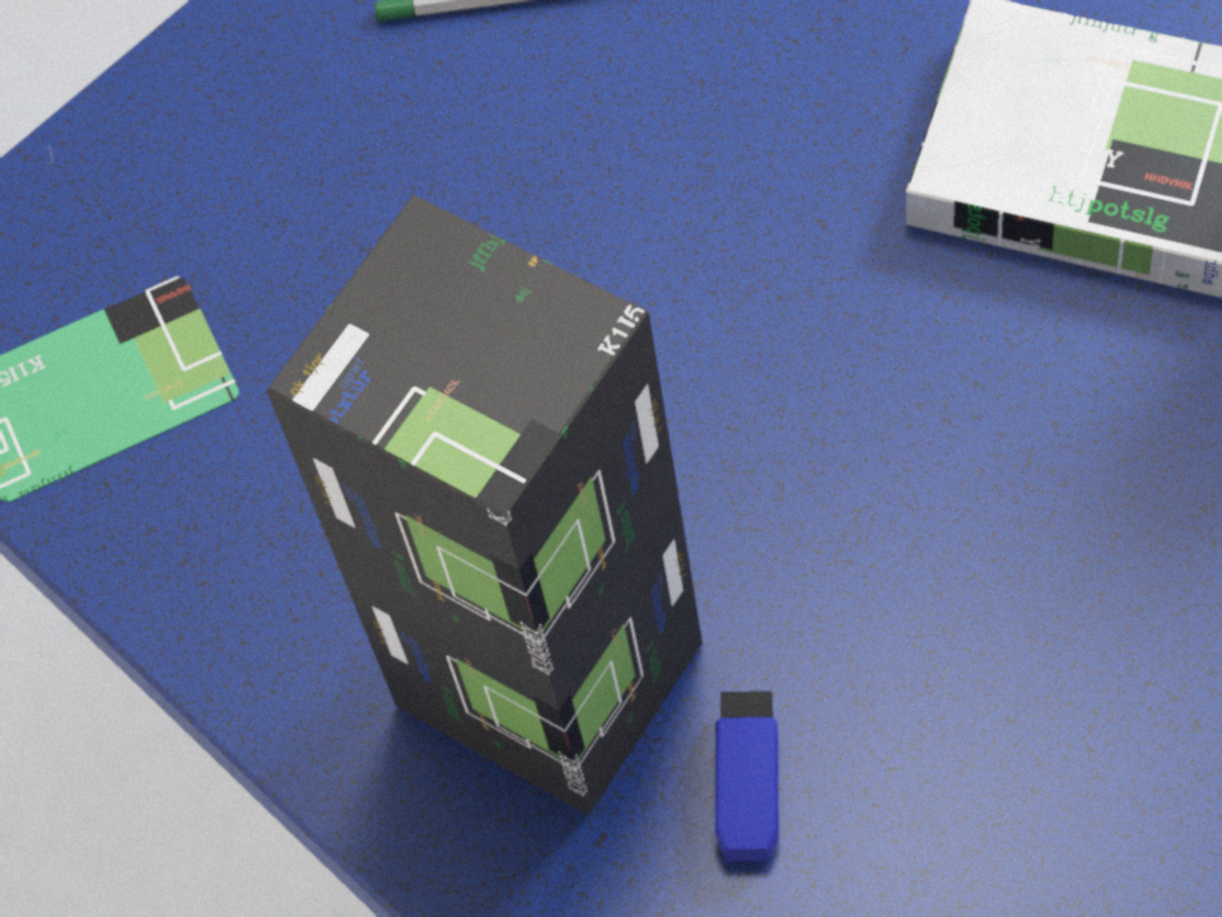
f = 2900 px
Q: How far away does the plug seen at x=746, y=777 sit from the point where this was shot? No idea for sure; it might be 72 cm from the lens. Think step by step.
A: Physical size: about 1.9 cm
Endpoints: (716, 775), (778, 775)
Size in pixels = 778 - 716 = 62 px
Depth = focal length * physical size / size in pixels = 2900 * 1.9 / 62 = 88.9 cm
